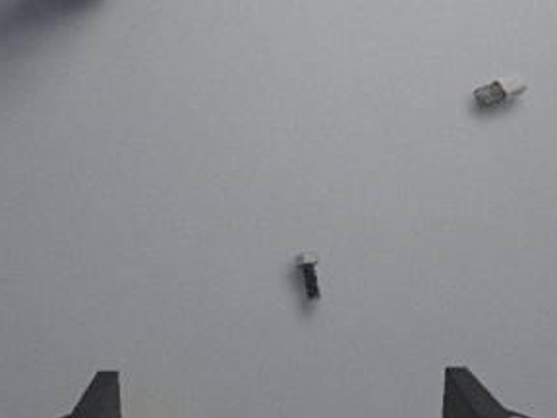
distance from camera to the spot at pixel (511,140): 43.3cm.
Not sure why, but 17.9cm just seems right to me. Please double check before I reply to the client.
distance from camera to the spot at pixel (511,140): 43.3cm.
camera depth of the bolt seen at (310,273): 36.3cm.
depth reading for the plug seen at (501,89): 43.1cm.
